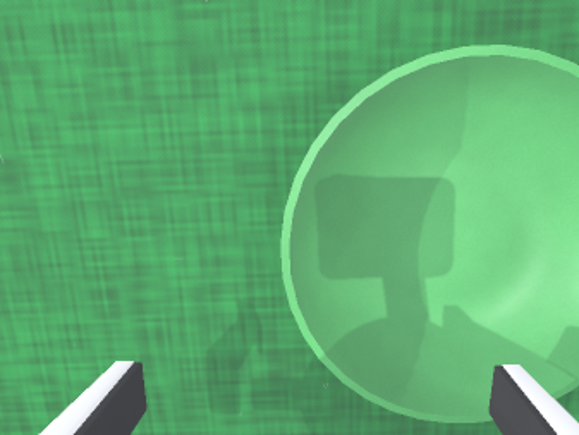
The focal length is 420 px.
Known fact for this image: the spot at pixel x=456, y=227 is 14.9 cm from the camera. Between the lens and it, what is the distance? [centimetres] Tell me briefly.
It's 14.9 cm away.

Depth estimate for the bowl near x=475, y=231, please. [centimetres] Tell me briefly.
The depth is 14.9 cm.

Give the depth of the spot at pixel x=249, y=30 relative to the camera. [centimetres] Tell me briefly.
The depth is 14.8 cm.

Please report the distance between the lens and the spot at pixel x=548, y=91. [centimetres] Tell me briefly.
The depth is 12.3 cm.

